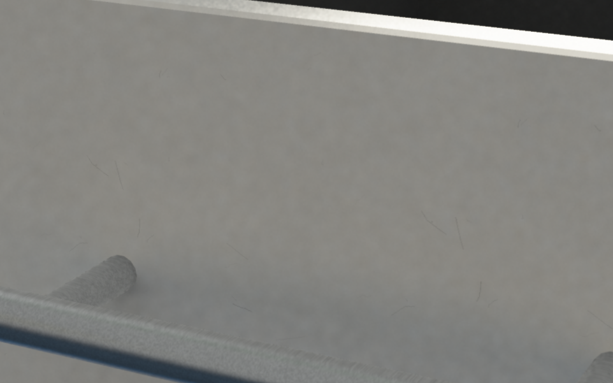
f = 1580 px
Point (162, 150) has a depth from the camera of 323 millimeters.
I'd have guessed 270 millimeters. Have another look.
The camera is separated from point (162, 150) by 323 millimeters.
